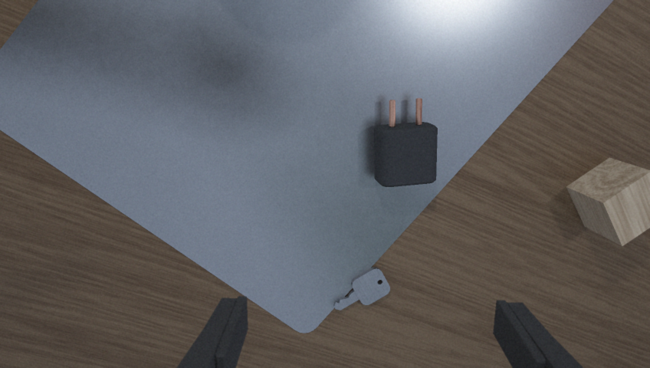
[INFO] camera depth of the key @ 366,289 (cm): 38
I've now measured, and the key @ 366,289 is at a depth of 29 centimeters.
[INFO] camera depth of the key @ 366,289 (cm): 29
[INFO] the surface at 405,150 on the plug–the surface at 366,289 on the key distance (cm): 9
